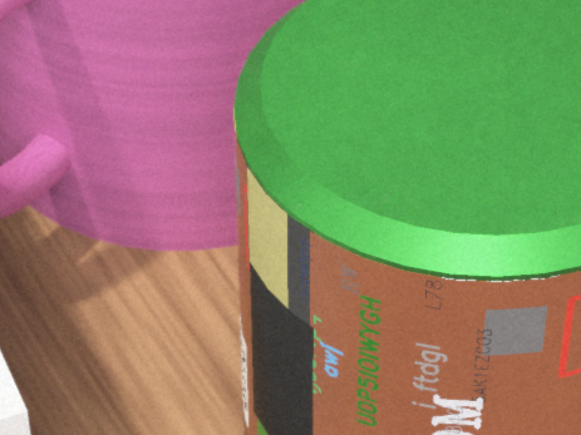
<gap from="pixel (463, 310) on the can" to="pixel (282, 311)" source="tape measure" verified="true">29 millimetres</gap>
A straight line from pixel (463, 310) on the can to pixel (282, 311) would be 29 millimetres long.
